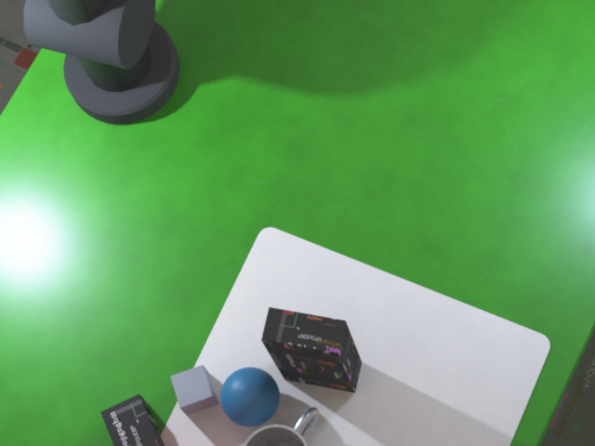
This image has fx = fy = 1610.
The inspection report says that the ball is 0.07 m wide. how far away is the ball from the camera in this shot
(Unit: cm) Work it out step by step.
True size ≈ 7.0 cm (as stated)
Endpoints: (220, 396), (279, 396)
Size in pixels = 279 - 220 = 59 px
Distance from the camera = focal length · true size / size in pixels = 1610 · 7.0 / 59 = 191.0 cm
